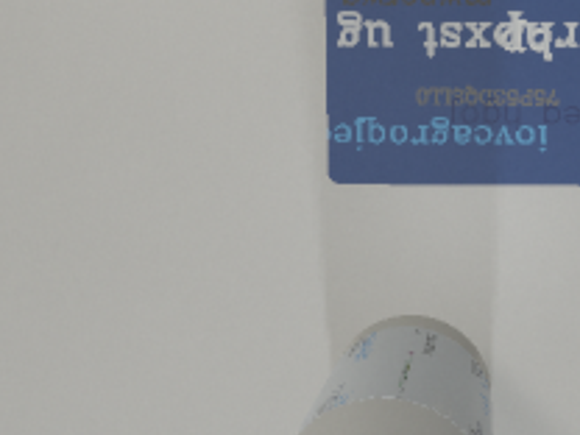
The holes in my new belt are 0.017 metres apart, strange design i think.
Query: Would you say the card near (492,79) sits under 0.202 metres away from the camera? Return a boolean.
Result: False
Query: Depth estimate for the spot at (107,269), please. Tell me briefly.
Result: The camera sees the spot at (107,269) at a depth of 0.281 metres.
